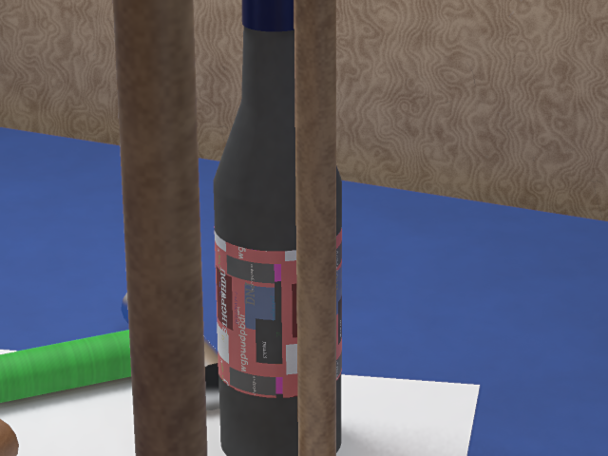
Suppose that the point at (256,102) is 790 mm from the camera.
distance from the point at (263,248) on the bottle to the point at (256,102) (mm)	66
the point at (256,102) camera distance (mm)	790
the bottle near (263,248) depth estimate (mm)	800
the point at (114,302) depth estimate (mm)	1026
